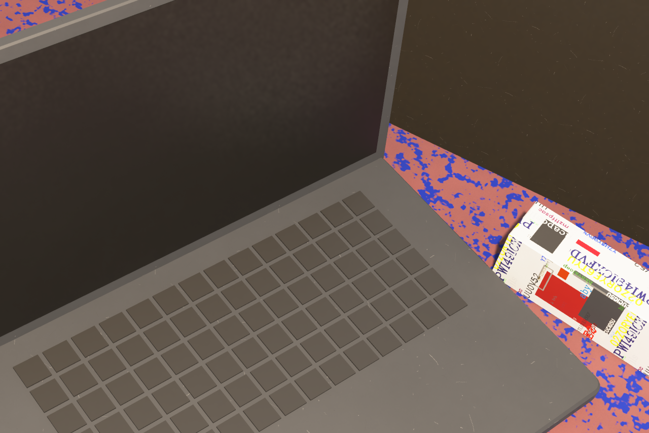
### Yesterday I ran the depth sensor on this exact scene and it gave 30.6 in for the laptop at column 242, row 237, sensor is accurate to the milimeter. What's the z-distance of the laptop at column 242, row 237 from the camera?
The camera is 30.6 in from the laptop at column 242, row 237.

